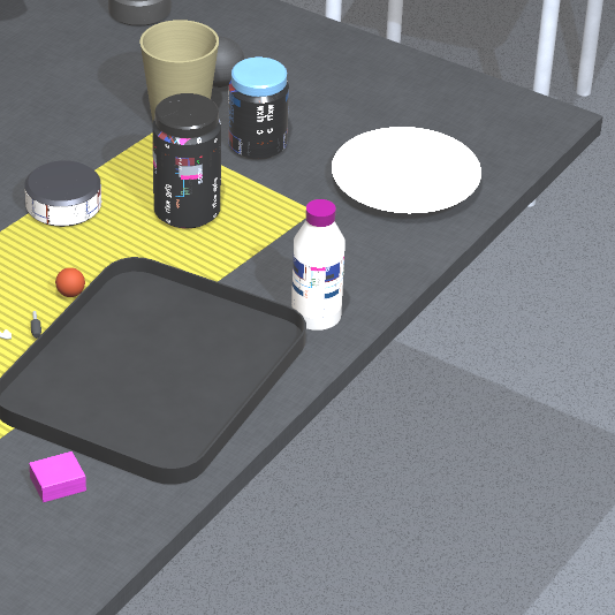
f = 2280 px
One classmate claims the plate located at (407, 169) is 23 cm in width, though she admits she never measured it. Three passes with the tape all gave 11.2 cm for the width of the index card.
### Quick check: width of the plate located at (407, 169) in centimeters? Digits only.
17

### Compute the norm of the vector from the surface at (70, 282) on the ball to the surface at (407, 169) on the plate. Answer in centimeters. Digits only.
44

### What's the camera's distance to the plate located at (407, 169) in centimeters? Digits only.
259

